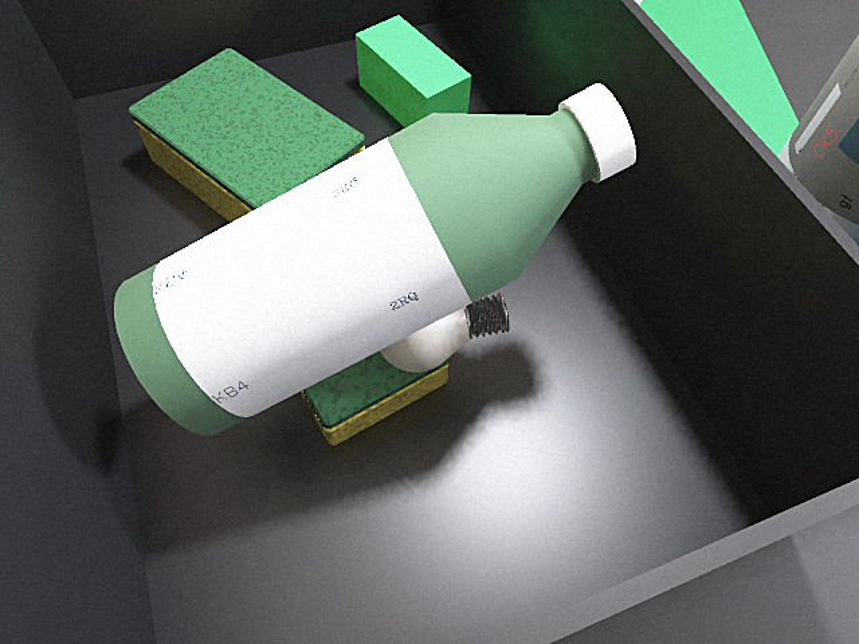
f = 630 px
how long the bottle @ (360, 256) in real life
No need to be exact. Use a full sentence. Along its longest axis, the bottle @ (360, 256) measures 17 centimeters.
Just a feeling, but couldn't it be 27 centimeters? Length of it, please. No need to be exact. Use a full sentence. The overall length of the bottle @ (360, 256) works out to 17 centimeters.
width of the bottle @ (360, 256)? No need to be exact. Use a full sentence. The width of the bottle @ (360, 256) is 6 centimeters.
